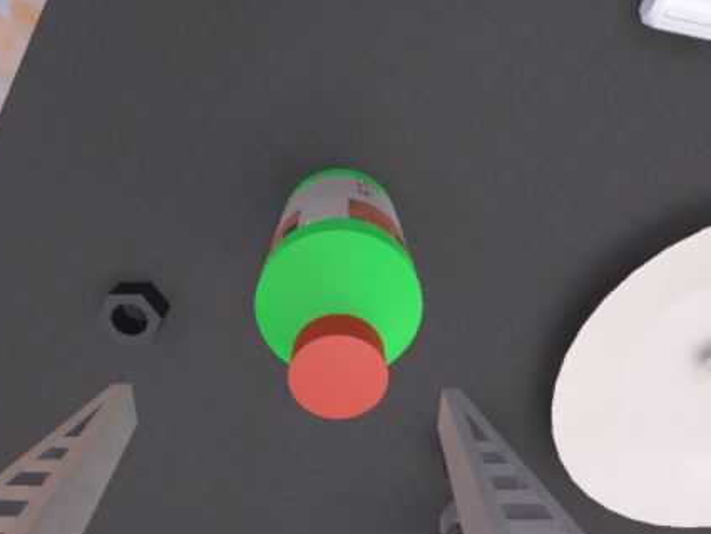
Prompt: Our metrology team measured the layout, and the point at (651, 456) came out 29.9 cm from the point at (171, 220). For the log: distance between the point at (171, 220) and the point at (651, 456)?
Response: The segment joining the point at (171, 220) and the point at (651, 456) has a length of 29.9 cm.

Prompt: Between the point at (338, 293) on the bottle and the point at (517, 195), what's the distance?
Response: The straight-line distance between the point at (338, 293) on the bottle and the point at (517, 195) is 13.4 cm.

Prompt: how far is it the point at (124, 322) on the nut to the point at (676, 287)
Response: A string stretched from the point at (124, 322) on the nut to the point at (676, 287) would measure 27.6 cm.

